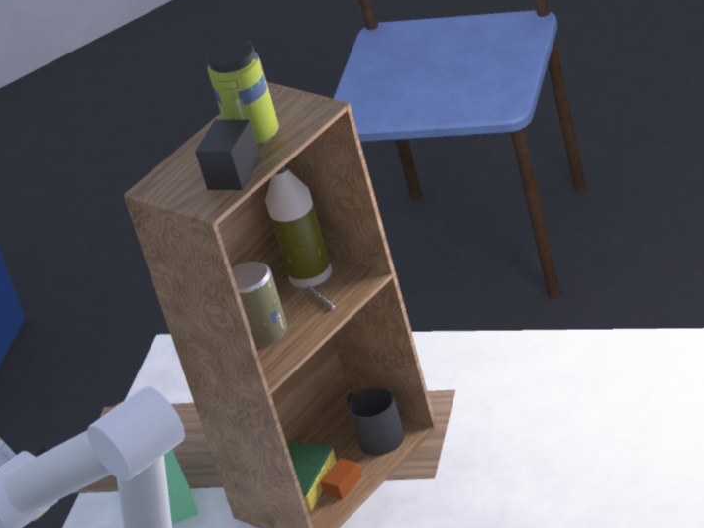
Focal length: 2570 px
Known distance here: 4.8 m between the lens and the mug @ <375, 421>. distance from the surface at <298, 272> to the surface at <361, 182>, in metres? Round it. 0.2 m
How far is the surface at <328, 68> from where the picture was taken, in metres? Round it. 7.6 m
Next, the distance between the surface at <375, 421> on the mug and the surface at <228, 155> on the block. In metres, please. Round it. 0.8 m
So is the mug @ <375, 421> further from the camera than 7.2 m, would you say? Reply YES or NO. NO
